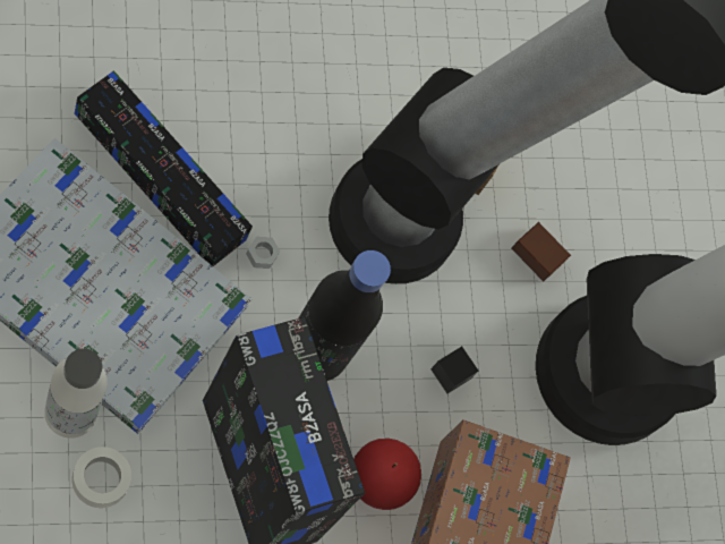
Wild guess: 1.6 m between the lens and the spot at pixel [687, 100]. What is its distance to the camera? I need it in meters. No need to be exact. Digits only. 1.9
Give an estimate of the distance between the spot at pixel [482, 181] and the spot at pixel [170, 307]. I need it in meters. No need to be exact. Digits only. 0.3
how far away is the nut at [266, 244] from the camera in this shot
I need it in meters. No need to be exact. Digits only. 1.8
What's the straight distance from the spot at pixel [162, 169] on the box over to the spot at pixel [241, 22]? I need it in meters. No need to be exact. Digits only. 0.2
